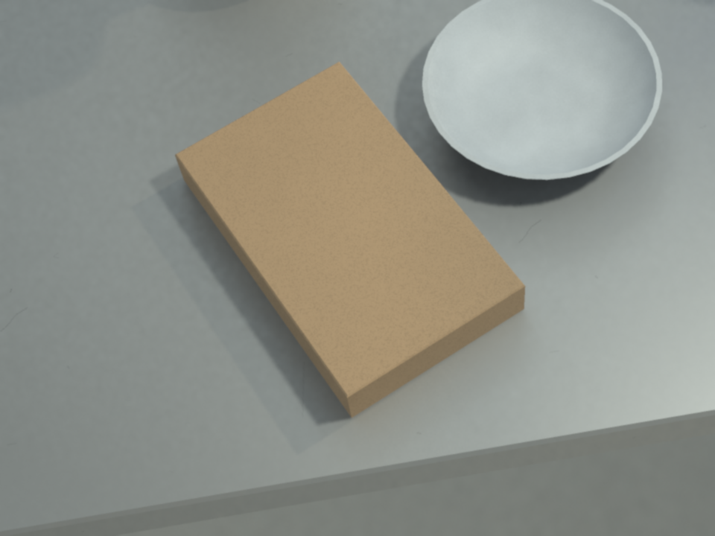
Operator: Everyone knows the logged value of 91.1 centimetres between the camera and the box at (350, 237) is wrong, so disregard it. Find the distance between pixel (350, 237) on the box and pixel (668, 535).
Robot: 84.9 centimetres
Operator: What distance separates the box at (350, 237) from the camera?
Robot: 70.4 centimetres
